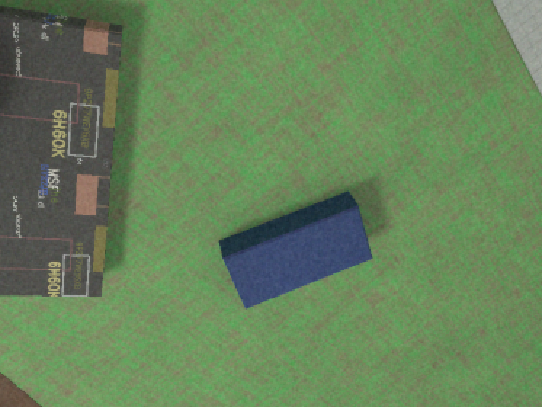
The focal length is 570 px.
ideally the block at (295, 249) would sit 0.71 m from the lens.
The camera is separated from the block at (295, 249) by 0.35 m.
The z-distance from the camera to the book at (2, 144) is 0.29 m.
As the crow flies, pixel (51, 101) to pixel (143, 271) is 0.12 m.
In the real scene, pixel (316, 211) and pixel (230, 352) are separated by 0.13 m, point to point.
